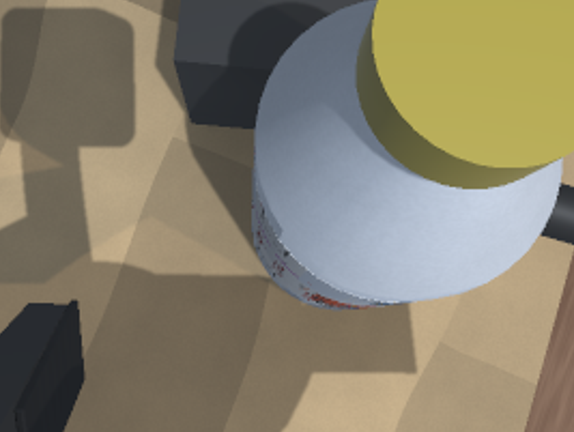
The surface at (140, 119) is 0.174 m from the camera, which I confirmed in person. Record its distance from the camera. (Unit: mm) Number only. 174
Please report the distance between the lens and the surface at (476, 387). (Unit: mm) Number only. 169
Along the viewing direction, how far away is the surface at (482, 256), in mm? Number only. 85
